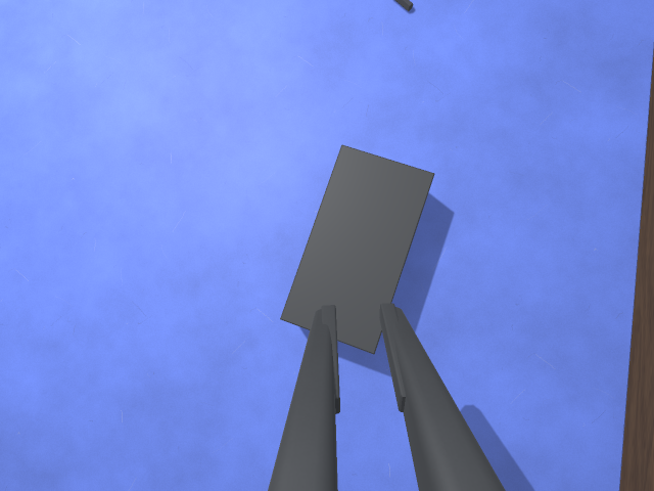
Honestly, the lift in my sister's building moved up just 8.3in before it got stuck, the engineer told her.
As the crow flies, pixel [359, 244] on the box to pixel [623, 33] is 9.5in.
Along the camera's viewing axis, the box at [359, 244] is 7.8in out.
